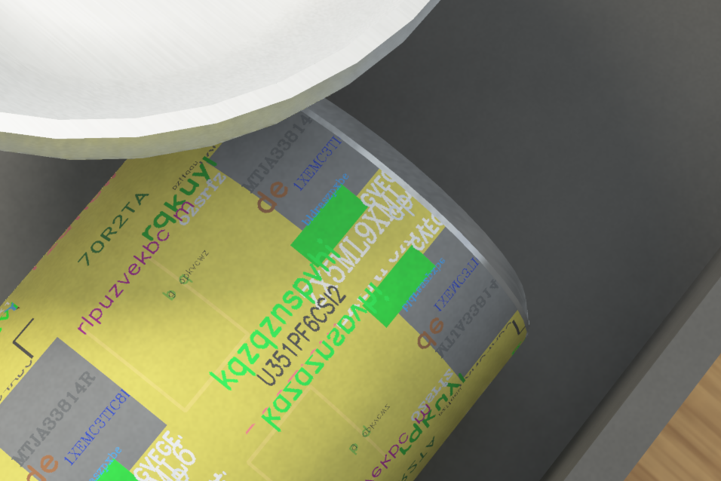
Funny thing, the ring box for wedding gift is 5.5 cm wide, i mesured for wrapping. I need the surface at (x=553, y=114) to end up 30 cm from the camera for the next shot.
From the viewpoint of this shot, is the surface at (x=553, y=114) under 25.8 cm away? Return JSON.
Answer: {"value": false}
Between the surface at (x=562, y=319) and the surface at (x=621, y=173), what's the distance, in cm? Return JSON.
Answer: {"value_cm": 3.3}
